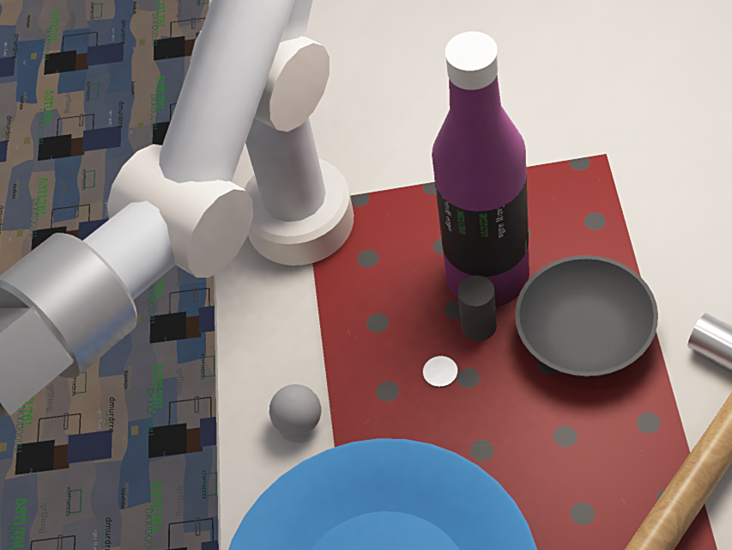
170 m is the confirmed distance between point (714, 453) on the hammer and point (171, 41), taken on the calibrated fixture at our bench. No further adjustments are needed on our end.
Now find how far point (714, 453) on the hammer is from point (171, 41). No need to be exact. 170 m can't be right. It looks like about 170 cm.
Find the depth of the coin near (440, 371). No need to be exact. 95 cm
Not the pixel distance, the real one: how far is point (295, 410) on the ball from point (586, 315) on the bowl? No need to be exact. 21 cm
